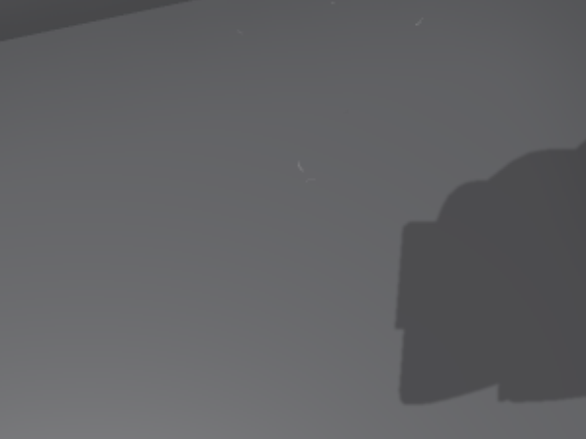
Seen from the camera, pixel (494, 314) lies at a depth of 0.212 m.
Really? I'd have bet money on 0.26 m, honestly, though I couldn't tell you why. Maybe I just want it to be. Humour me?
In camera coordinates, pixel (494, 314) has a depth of 0.212 m.
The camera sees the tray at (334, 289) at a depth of 0.217 m.
